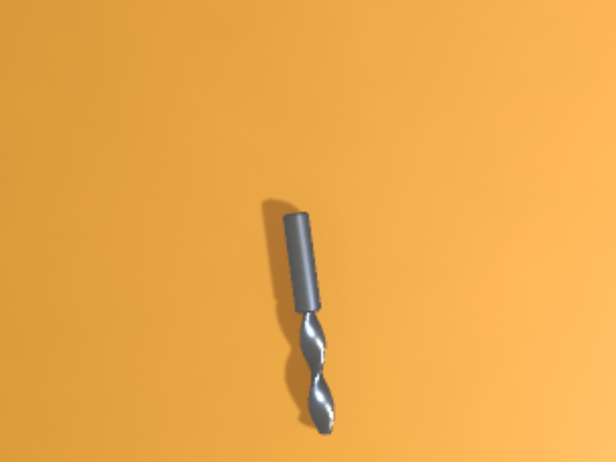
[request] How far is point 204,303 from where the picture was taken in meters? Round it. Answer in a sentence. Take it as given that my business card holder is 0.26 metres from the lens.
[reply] It's 0.46 metres away.
